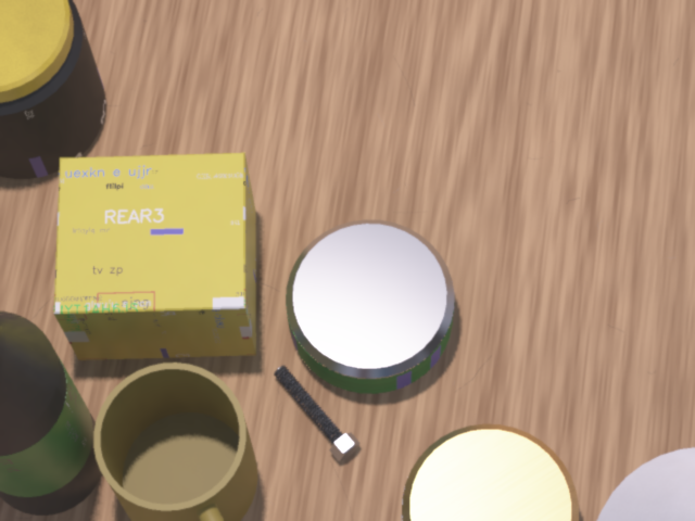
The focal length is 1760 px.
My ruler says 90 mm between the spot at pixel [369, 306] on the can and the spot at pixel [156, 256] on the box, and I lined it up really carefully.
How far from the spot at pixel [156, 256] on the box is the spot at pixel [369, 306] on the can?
90 mm
